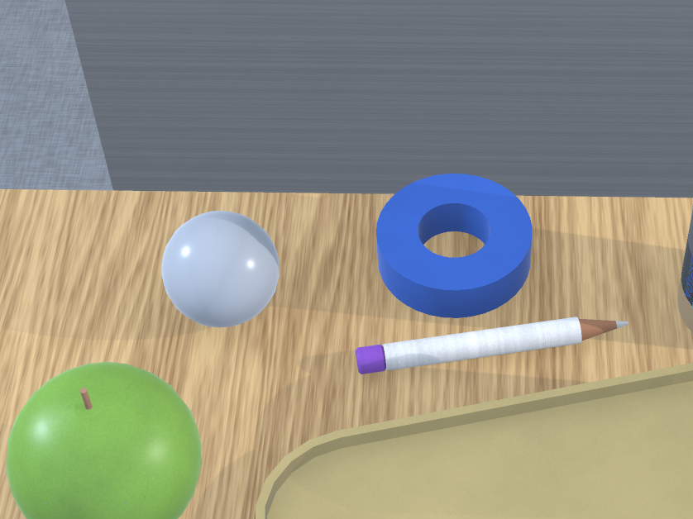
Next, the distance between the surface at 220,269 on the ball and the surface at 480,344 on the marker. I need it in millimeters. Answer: 112 mm or so.
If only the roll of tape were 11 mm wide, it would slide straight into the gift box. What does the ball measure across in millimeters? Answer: 48 mm wide.
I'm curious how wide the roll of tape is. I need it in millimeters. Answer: My estimate is 67 mm.
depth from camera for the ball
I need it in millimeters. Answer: 614 mm or so.
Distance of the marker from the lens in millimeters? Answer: 629 mm.
